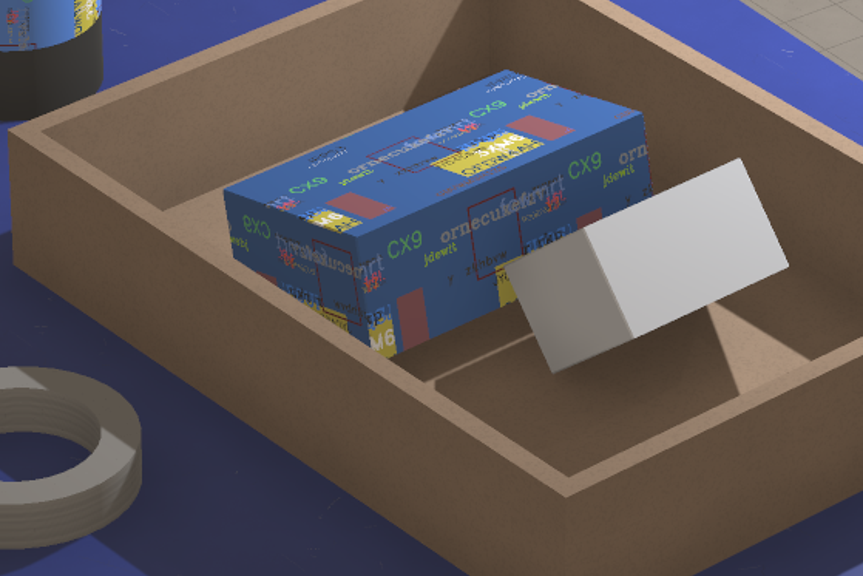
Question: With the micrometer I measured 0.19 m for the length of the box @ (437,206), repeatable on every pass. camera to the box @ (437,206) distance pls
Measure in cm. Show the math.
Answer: Actual span: about 19.0 cm (from the question)
Opposite edges: (277, 285), (644, 130)
Apparent span = sqrt((644 - 277)^2 + (285 - 130)^2) = 398 px
Focal length: about 5820 px
Distance from the camera = focal length * actual span / apparent span = 5820 * 19.0 / 398 = 277.8 cm
